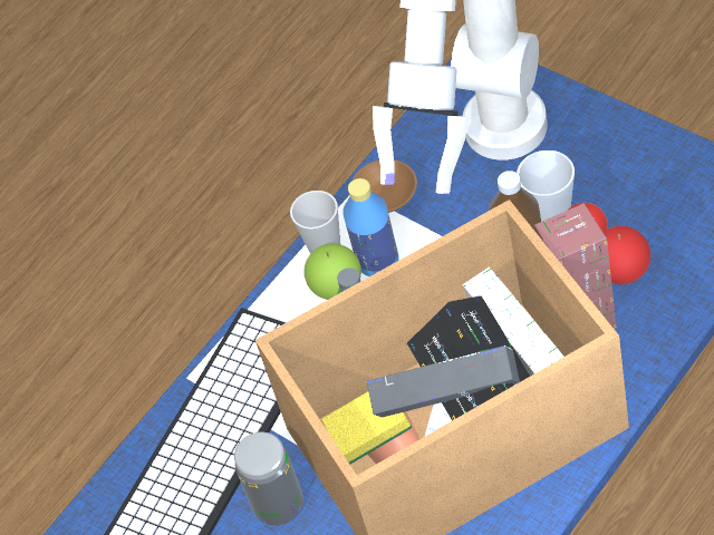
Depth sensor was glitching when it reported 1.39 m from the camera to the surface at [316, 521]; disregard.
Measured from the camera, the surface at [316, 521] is 2.76 m away.
